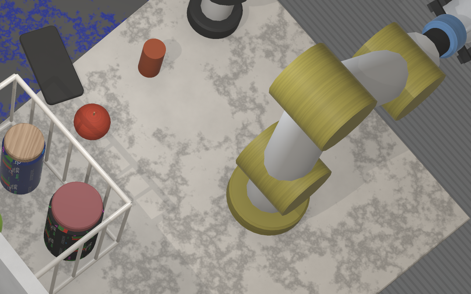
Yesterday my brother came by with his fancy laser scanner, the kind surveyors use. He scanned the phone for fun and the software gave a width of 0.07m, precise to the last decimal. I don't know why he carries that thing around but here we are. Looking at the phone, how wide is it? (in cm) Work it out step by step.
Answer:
Physical size = 7.0 cm (as stated)
Answer: 7.0 cm
